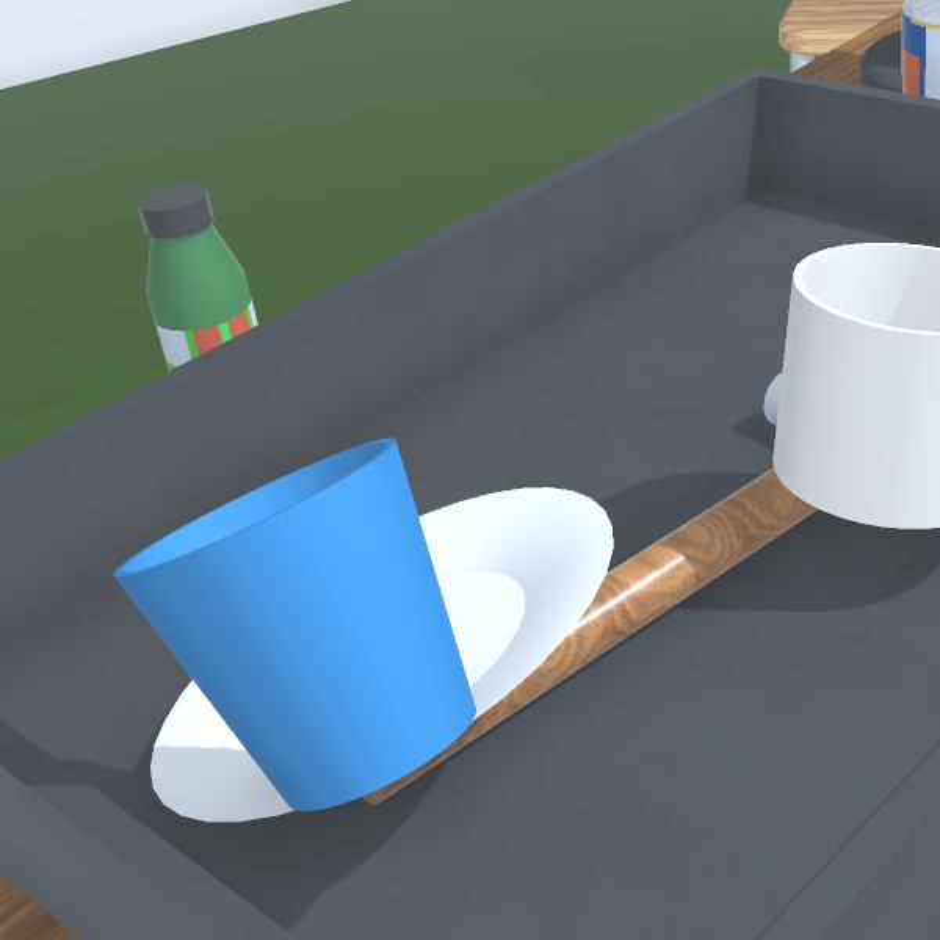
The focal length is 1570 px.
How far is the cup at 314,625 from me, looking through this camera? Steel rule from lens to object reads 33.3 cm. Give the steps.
Depth ≈ 33.3 cm (from the question)
Answer: 33.3 cm
